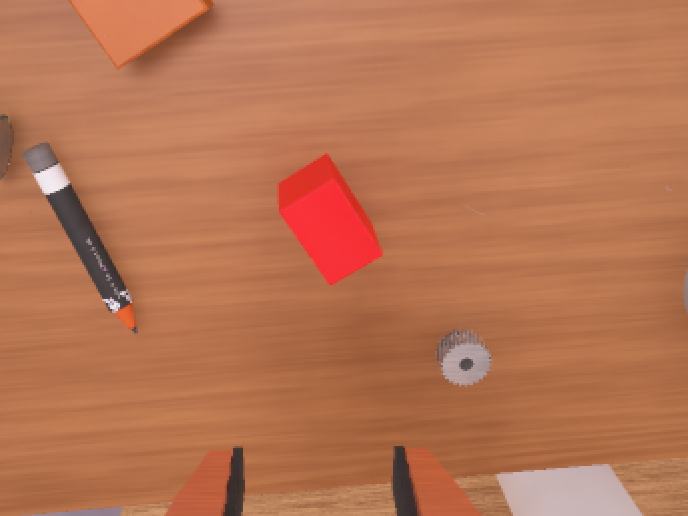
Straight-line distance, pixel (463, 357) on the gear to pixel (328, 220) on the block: 13 cm.
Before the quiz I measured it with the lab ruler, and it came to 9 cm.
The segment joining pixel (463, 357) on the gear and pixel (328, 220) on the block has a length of 9 cm.
